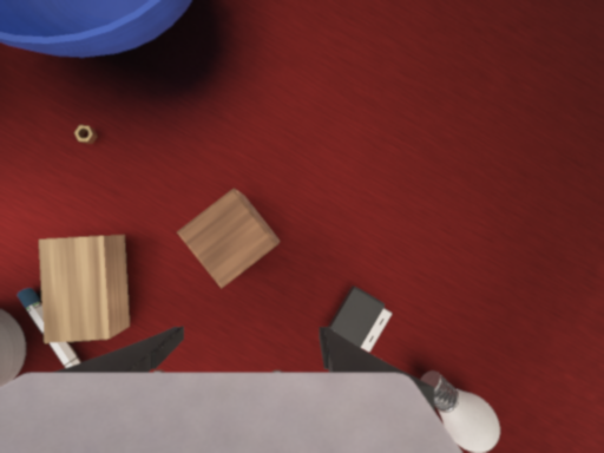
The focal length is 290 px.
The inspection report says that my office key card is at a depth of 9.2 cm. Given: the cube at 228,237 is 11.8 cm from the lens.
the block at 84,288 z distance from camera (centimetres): 12.8
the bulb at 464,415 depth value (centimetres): 13.1
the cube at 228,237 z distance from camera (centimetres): 11.8
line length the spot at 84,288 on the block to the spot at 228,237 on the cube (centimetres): 7.1
